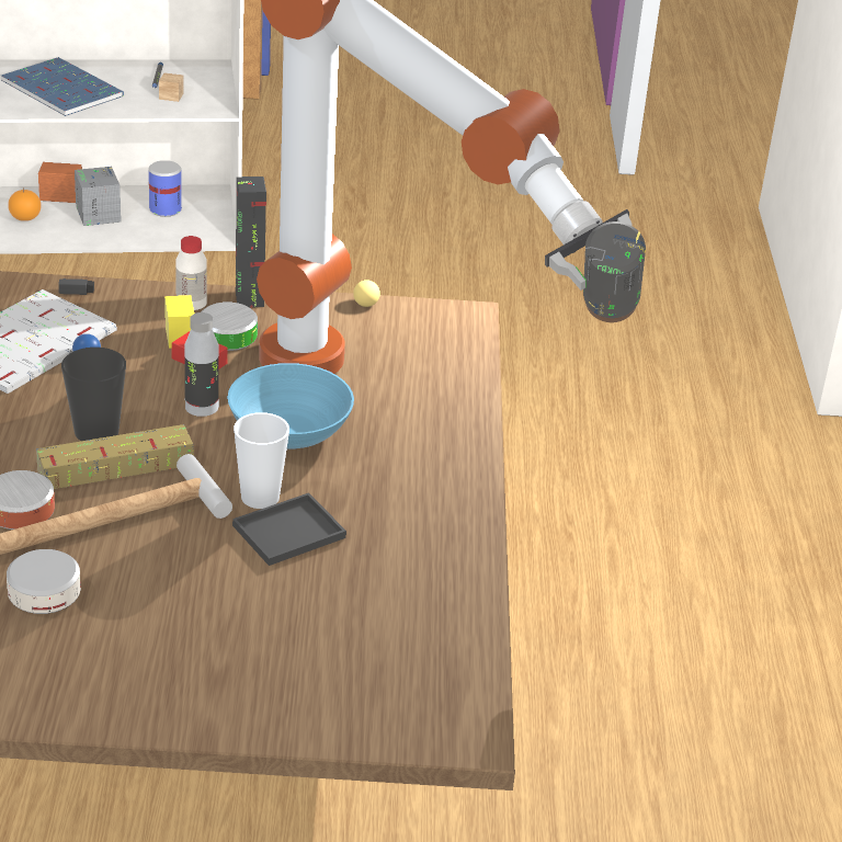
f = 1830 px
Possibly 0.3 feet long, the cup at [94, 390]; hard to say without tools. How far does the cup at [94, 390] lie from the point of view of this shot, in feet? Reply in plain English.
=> 7.7 feet from the camera.
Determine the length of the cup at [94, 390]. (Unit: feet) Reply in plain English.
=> It's about 0.4 feet long.
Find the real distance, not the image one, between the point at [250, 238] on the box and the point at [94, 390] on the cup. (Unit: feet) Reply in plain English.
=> Looks like 1.4 feet.
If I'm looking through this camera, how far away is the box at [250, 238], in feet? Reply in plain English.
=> Looks like 8.7 feet.
